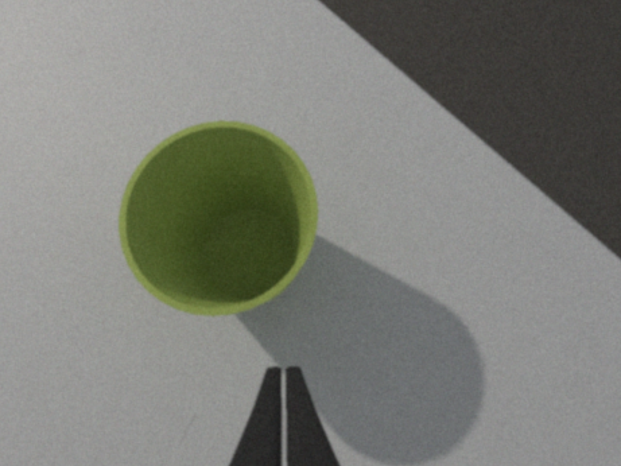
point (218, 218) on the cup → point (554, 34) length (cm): 101.6
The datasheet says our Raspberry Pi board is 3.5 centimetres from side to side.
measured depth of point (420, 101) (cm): 31.6
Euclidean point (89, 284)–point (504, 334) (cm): 24
